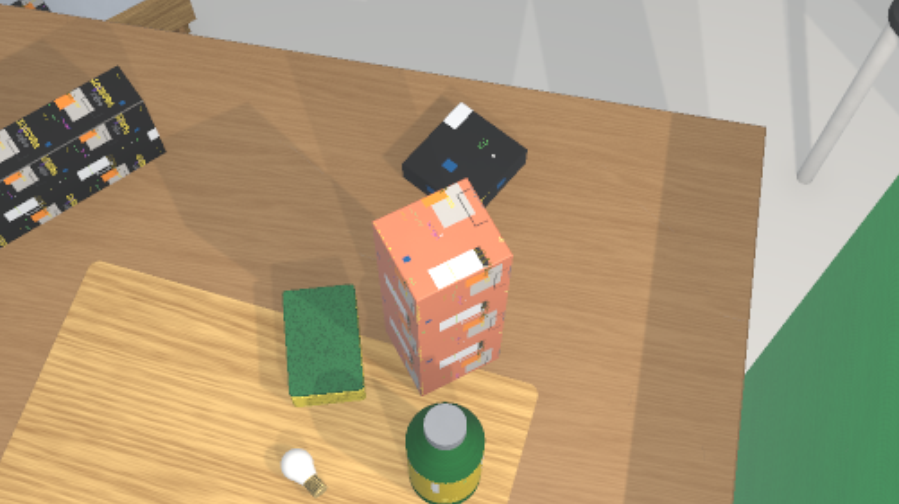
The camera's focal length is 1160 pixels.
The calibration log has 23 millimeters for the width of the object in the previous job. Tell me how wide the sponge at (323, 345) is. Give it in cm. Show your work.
Depth ≈ 93.1 cm
Edges: (285, 349), (360, 342)
Span in pixels = √((360 − 285)² + (349 − 342)²) = 75 px
Physical span = depth × span in pixels / focal length = 93.1 × 75 / 1160 = 6.0 cm
